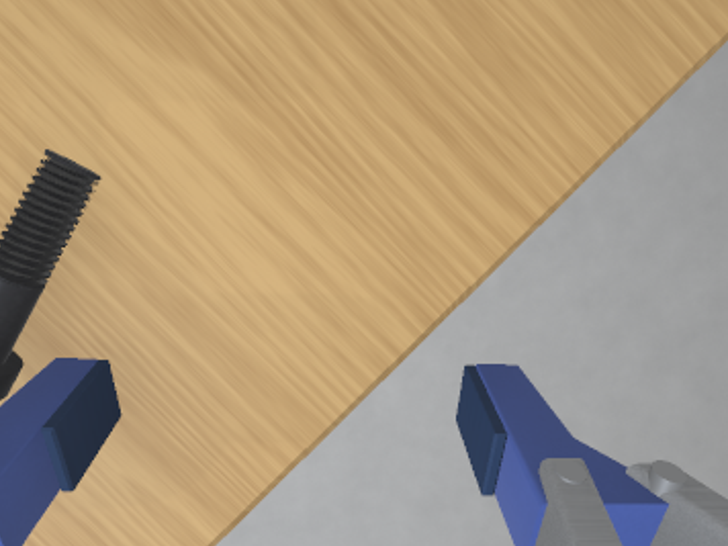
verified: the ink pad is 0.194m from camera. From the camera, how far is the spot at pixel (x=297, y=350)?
About 0.11m from the camera.
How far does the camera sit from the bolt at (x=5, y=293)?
About 0.09m from the camera.
